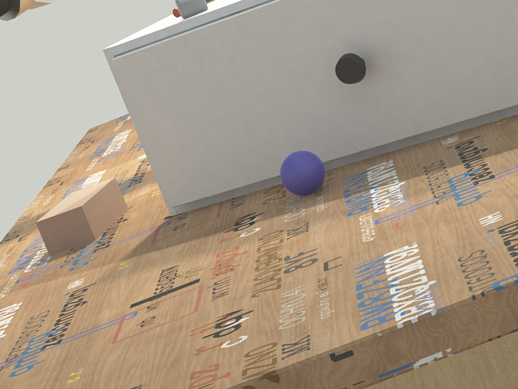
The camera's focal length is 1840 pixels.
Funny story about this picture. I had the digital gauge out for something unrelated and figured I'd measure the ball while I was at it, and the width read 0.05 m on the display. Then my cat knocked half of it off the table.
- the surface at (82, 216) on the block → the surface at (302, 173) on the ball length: 0.41 m
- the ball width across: 0.05 m
